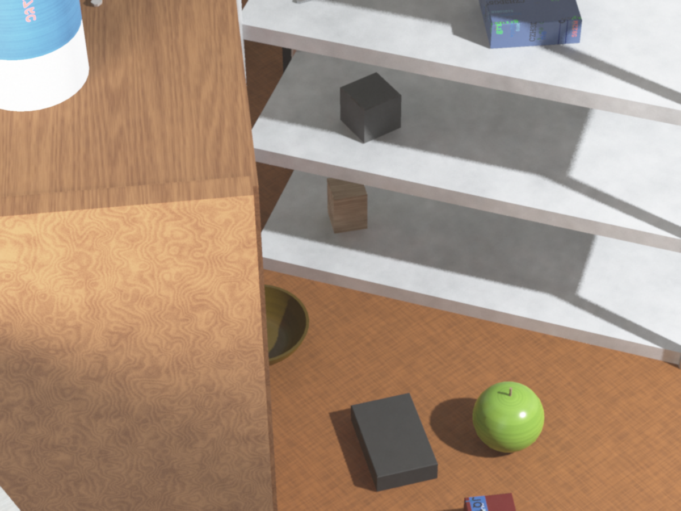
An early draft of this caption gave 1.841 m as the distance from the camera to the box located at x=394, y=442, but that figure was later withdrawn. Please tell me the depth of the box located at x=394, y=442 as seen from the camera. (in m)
around 1.621 m
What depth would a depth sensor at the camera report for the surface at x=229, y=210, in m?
around 1.029 m
